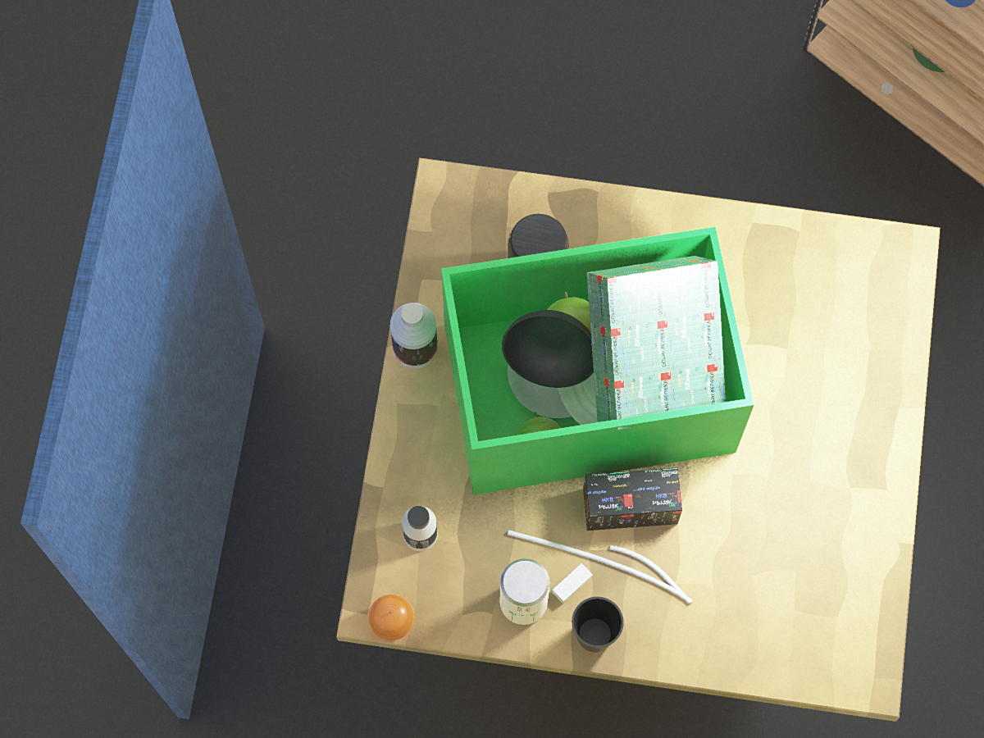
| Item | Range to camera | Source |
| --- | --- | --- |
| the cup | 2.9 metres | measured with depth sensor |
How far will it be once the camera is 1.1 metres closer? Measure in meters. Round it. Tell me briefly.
Going by the figure you gave, it's 1.8 metres.
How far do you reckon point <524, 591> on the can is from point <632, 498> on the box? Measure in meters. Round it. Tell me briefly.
I get 0.2 metres.
